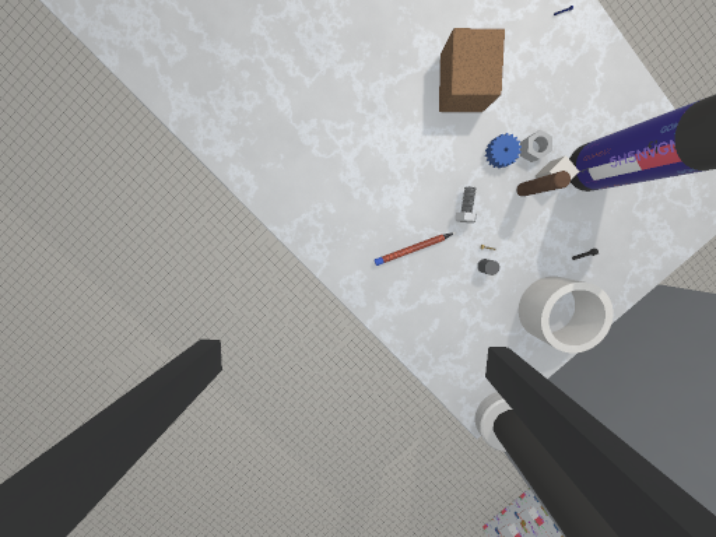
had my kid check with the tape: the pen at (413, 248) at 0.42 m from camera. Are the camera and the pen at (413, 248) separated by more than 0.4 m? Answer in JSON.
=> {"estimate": true}
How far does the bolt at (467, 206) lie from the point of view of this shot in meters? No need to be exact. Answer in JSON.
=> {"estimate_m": 0.41}
